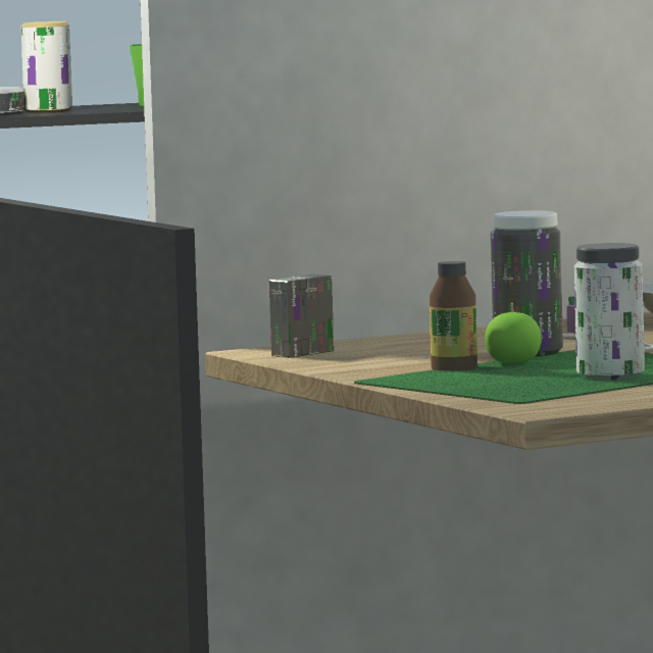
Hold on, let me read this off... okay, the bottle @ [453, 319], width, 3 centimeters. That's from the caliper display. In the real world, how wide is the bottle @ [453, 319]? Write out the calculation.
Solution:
Real span = 3.0 cm (from the question)
Answer: 3.0 cm
